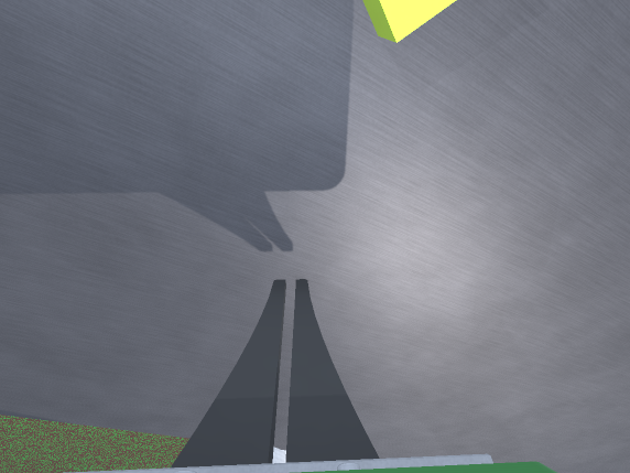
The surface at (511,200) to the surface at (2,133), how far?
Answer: 193 mm
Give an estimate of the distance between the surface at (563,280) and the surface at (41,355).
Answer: 303 mm
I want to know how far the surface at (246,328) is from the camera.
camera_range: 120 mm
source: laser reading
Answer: 120 mm
